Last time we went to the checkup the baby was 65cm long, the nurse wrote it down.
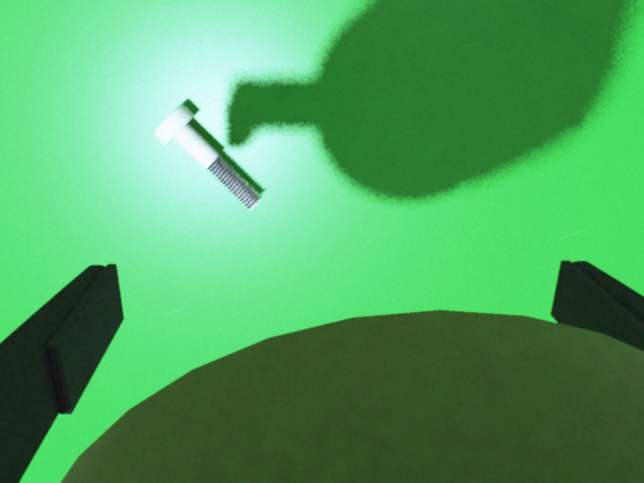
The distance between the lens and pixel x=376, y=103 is 20cm.
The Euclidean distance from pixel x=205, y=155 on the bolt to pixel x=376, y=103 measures 7cm.
